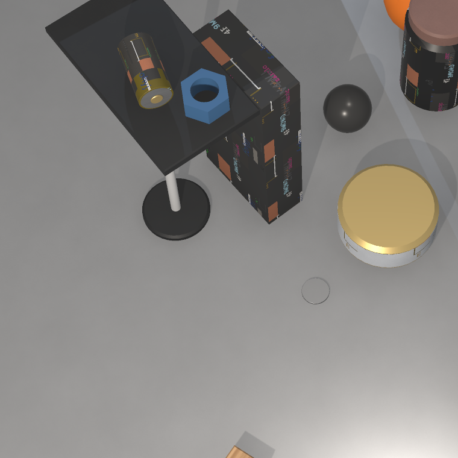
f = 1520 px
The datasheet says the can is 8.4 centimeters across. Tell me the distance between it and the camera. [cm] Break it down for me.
Actual size = 8.4 cm (as stated)
Opposite edges: (338, 214), (438, 217)
Size in the image = √((438 − 338)² + (217 − 214)²) = 100 px
Distance from the camera = focal length × actual size ÷ size in the image = 1520 × 8.4 ÷ 100 = 127.7 cm
